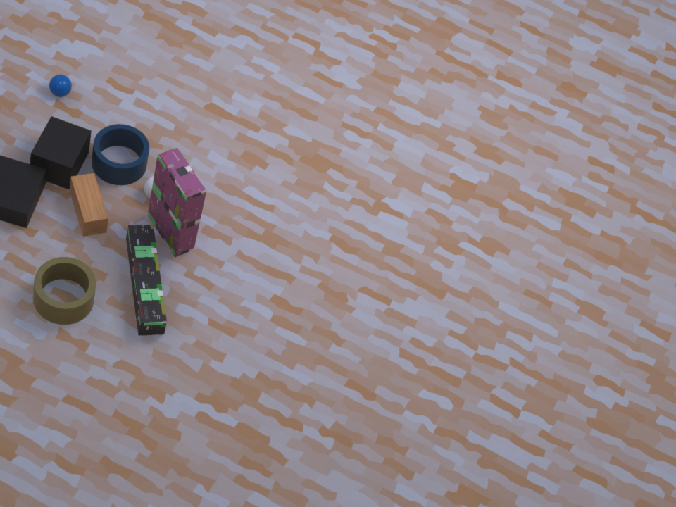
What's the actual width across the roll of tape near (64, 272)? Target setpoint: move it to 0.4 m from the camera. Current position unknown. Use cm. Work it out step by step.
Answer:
Distance ≈ 249.7 cm
Edges: (34, 288), (94, 293)
Apparent size = √((94 - 34)² + (293 - 288)²) = 60 px
Focal length ≈ 1570 px
True size = distance · apparent size / focal length = 249.7 · 60 / 1570 = 9.5 cm
